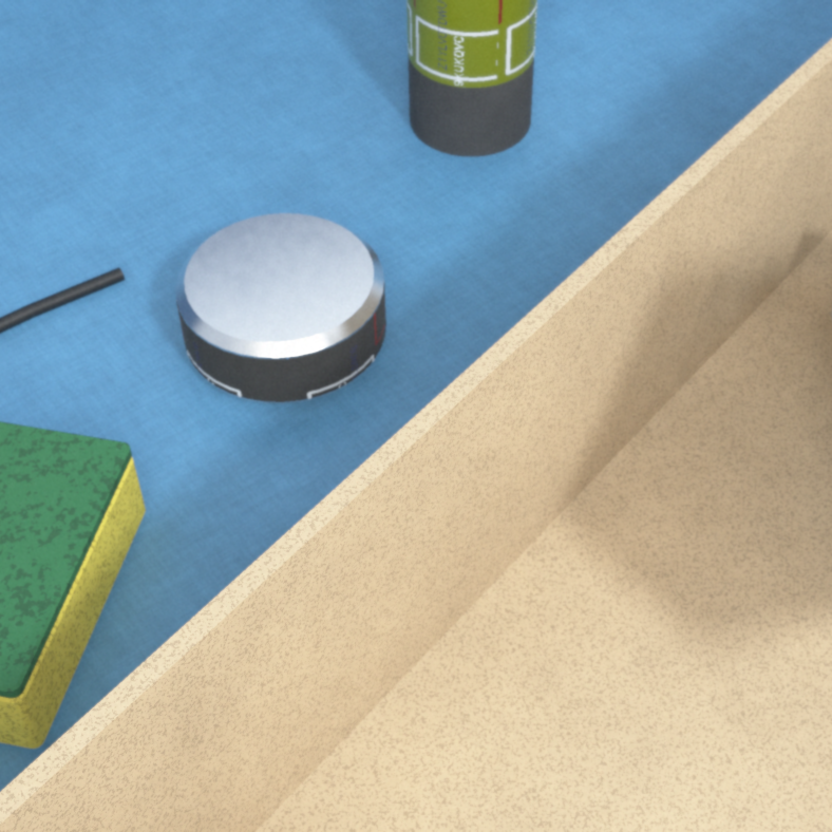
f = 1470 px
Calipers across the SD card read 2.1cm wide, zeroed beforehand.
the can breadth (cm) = 8.2
